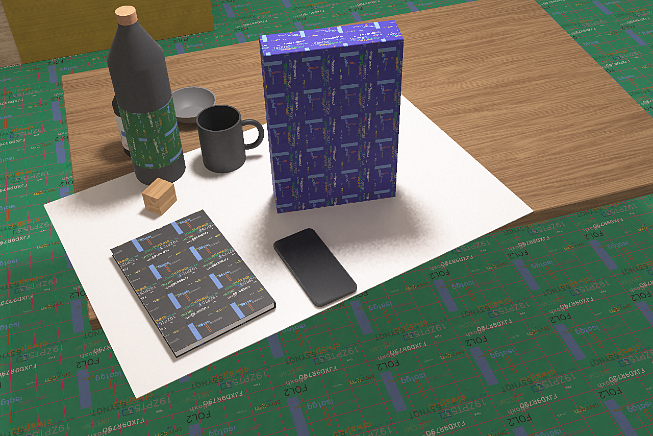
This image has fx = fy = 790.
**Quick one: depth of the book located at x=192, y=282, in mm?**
1180 millimeters

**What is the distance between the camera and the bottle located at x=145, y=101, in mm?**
1234 millimeters

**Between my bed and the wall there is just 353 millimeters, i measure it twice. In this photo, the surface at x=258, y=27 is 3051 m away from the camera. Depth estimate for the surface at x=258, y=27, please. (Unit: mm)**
Roughly 3051 millimeters. The 3051 m figure must have the wrong number or unit.

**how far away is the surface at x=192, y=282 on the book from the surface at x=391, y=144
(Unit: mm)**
375 millimeters

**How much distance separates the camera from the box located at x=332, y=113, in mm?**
1180 millimeters

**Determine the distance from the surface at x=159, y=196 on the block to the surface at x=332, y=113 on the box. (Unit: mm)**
323 millimeters

